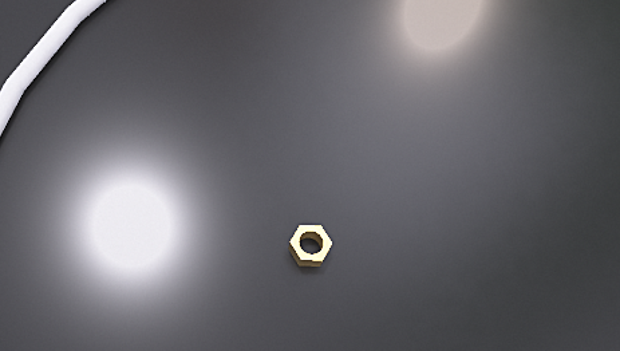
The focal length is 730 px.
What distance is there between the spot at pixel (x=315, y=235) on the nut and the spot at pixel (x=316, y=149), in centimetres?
2.8

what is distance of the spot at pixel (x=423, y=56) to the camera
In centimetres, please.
23

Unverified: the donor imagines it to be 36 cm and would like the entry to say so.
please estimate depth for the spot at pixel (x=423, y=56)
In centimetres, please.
23

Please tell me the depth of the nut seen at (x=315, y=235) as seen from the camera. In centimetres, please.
19.6

